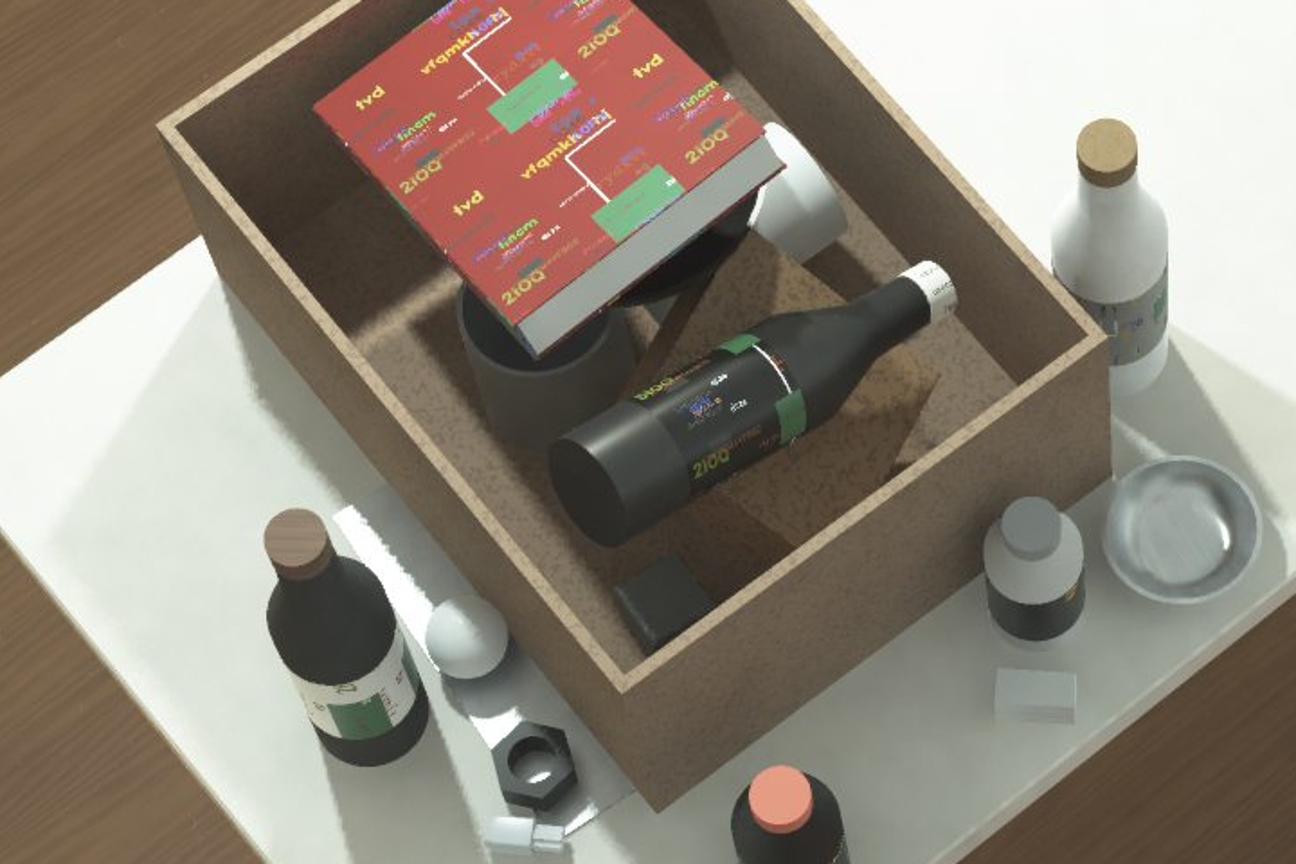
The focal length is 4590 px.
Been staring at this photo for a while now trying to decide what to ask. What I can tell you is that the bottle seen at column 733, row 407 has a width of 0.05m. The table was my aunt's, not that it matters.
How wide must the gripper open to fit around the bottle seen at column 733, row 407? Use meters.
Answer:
0.05m, going by the figure you gave.
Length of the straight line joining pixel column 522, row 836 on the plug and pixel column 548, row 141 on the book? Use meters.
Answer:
I get 0.3m.
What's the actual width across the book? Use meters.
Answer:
0.14m wide.
